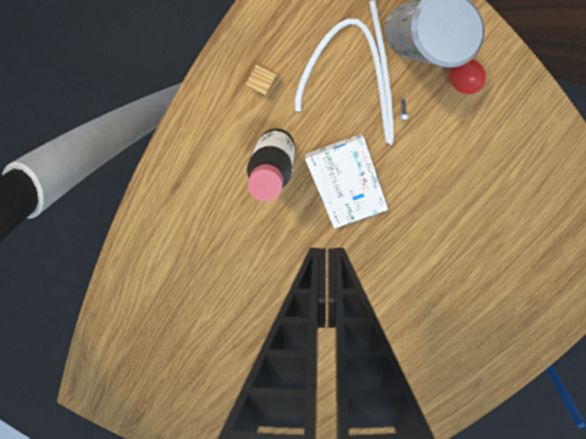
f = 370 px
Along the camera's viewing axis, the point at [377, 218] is 18.5 in out.
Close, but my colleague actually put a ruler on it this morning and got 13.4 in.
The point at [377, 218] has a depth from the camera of 13.4 in.
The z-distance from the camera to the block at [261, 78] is 10.6 in.
